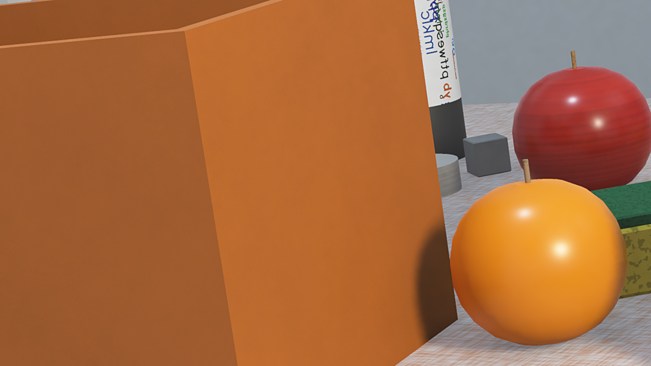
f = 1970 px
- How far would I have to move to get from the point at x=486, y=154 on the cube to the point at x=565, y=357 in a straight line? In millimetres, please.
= 431
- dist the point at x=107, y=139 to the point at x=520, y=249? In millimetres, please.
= 188
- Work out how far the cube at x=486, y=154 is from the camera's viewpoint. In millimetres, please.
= 1260
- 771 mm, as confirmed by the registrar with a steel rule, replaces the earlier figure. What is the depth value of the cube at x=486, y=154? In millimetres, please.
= 771
